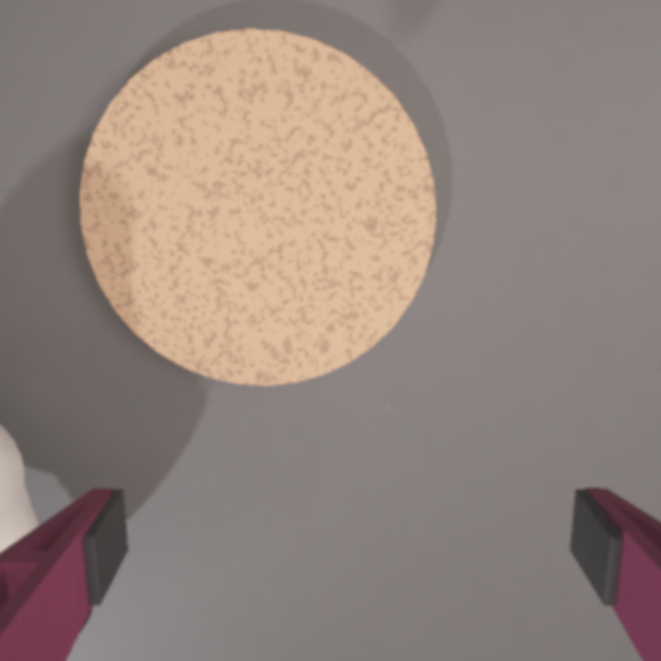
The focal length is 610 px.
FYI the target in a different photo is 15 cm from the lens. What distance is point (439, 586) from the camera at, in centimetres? ~20 cm
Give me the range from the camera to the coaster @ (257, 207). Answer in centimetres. ~16 cm
